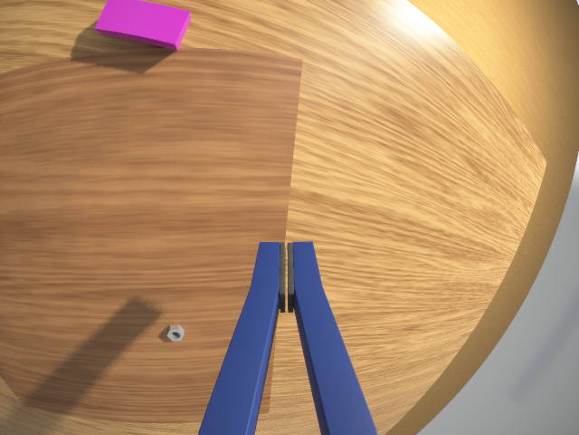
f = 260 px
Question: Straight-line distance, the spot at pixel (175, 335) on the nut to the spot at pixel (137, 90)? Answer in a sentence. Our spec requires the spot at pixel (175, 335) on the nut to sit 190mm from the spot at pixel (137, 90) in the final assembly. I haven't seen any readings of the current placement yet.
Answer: I'd say 186mm.

